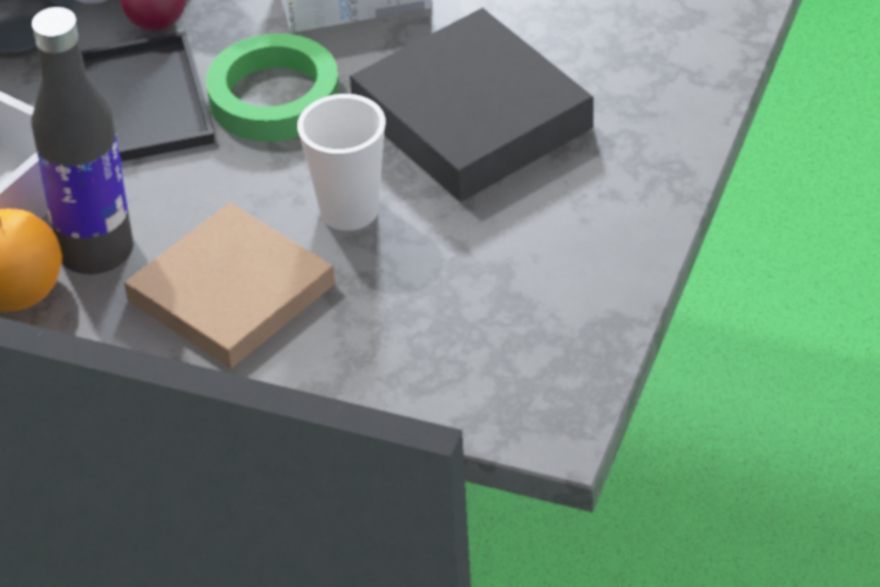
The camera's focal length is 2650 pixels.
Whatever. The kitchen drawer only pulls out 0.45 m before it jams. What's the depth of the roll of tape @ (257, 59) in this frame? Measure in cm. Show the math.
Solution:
Actual span ≈ 10.5 cm
Endpoints: (208, 94), (337, 81)
Span in pixels = √((337 - 208)² + (94 - 81)²) = 130 px
Depth = focal length × actual span / span in pixels = 2650 × 10.5 / 130 = 214.0 cm
